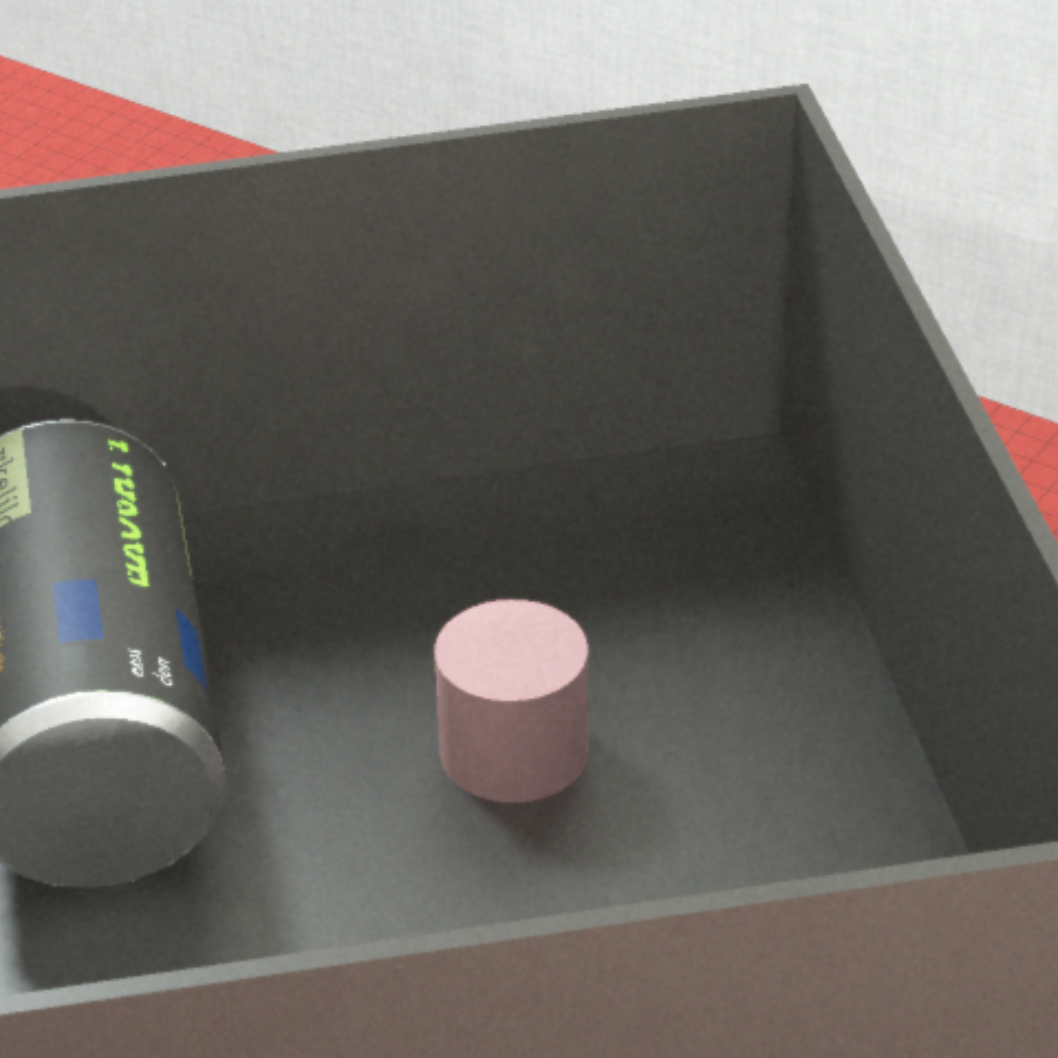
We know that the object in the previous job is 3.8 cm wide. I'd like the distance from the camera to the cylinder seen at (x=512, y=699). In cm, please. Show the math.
Physical span ≈ 3.9 cm
Edges: (437, 700), (587, 700)
Apparent span = 587 - 437 = 150 px
Focal length ≈ 2950 px
Distance = focal length × physical span / apparent span = 2950 × 3.9 / 150 = 76.7 cm
